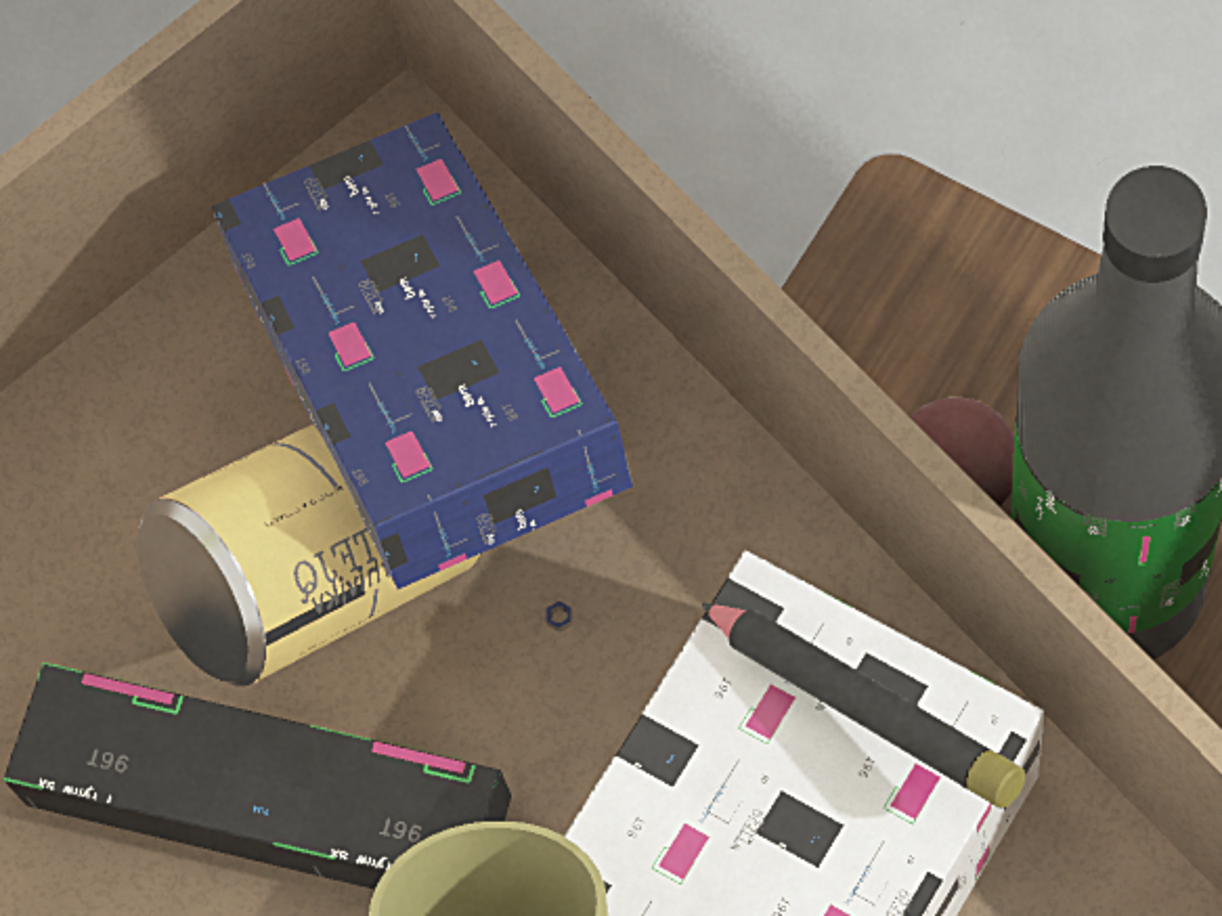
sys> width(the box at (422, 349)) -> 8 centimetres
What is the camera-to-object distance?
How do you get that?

Actual size = 8.0 cm (from the question)
Edge pixels: (304, 406), (537, 287)
Size in the image = √((537 − 304)² + (406 − 287)²) = 262 px
Focal length ≈ 3310 px
Distance from the camera = focal length × actual size / size in the image = 3310 × 8.0 / 262 = 101.1 cm
